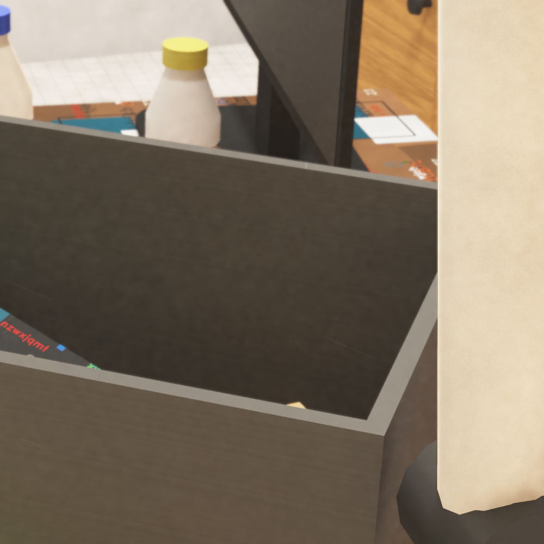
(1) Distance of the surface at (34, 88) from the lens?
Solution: The surface at (34, 88) sits about 3276 millimetres away.
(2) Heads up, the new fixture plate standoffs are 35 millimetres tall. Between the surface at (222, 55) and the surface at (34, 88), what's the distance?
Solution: Estimated: 453 millimetres.
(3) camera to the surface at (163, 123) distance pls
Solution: It's roughly 1086 millimetres from the lens.
